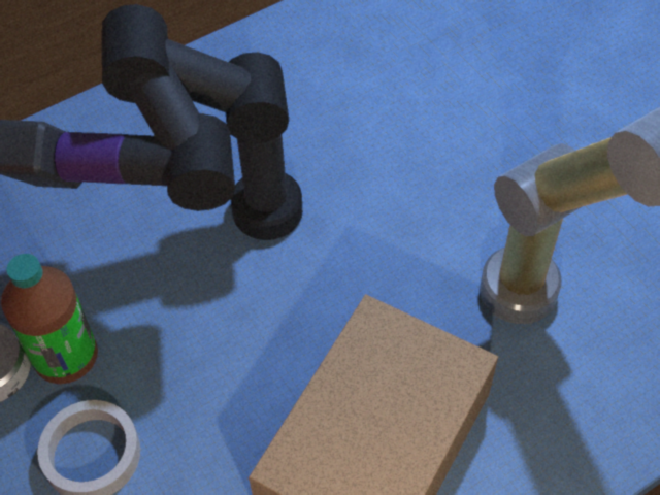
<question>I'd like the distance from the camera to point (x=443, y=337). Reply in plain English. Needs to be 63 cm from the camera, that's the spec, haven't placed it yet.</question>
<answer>100.8 cm, roughly.</answer>
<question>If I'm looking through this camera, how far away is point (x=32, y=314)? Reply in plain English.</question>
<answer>About 97.7 cm.</answer>
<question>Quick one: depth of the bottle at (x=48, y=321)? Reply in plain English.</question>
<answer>Somewhere near 98.4 cm.</answer>
